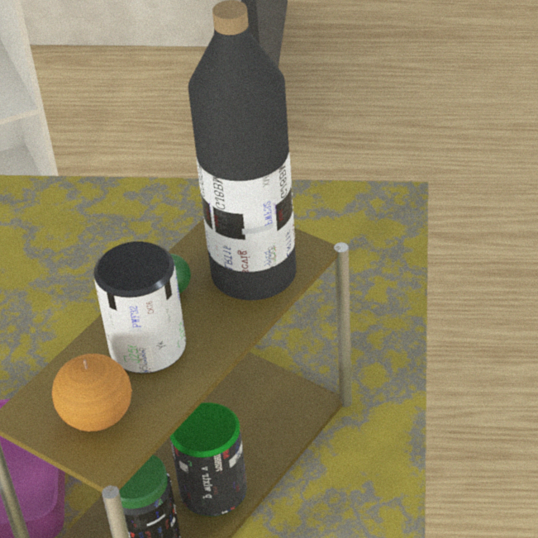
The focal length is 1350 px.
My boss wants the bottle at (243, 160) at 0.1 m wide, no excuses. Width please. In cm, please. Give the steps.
Depth ≈ 125.1 cm
Endpoints: (196, 153), (288, 146)
Size in pixels = √((288 − 196)² + (153 − 146)²) = 92 px
Physical size = depth × size in pixels ÷ focal length = 125.1 × 92 ÷ 1350 = 8.5 cm
